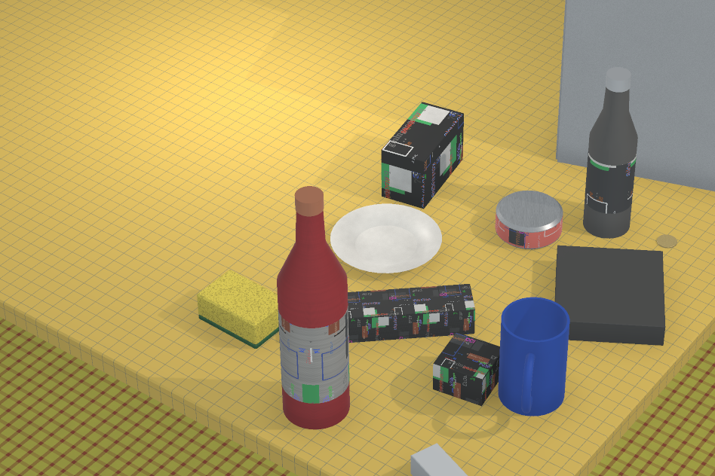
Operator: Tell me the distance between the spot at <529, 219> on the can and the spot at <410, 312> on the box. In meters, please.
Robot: 0.24 m
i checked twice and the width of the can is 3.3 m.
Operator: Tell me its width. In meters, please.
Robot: Roughly 0.08 m. The 3.3 m figure must have the wrong number or unit.
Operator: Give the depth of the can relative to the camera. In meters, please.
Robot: 2.37 m
